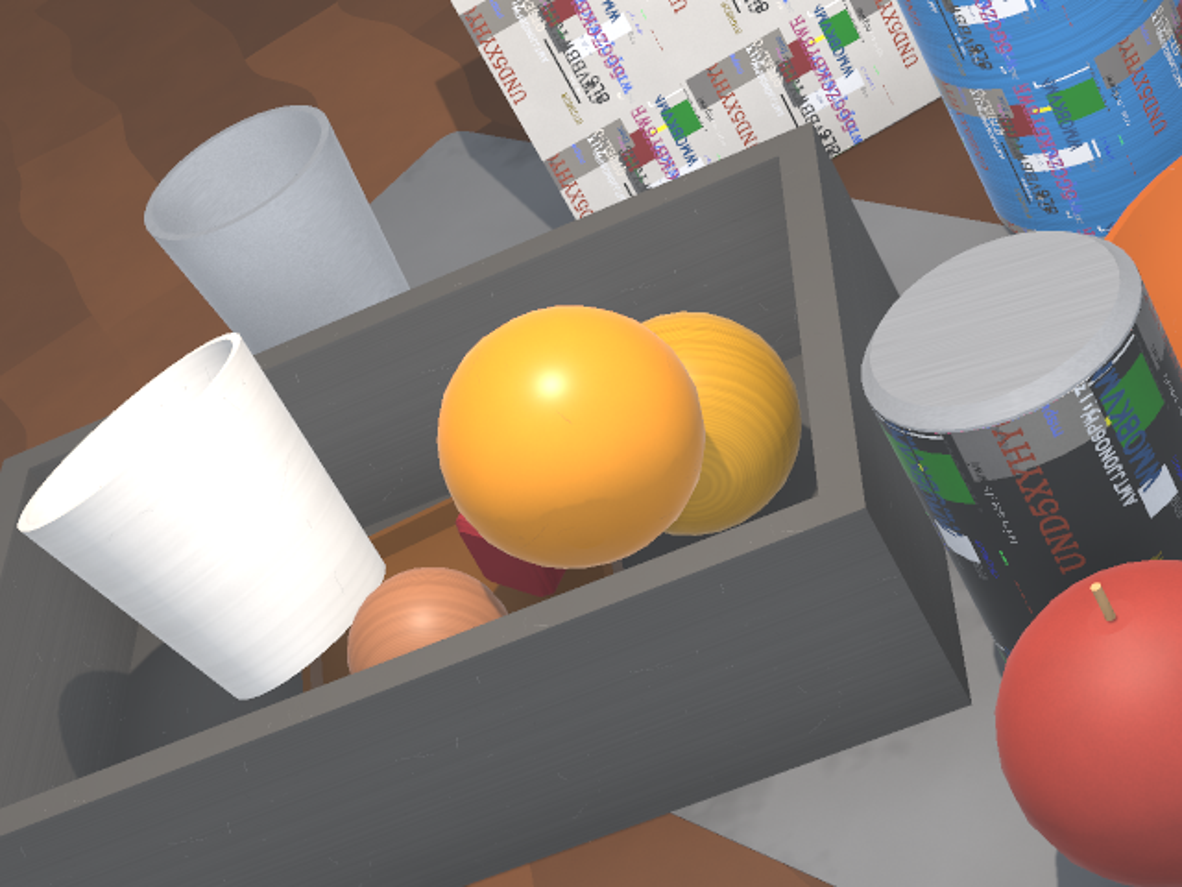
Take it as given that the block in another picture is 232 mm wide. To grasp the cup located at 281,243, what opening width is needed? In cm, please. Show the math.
Distance from the camera ≈ 95.8 cm
Opposite edges: (185, 273), (359, 188)
Size in the image = √((359 - 185)² + (273 - 188)²) = 194 px
Focal length ≈ 2830 px
True size = distance from the camera · size in the image / focal length = 95.8 · 194 / 2830 = 6.6 cm
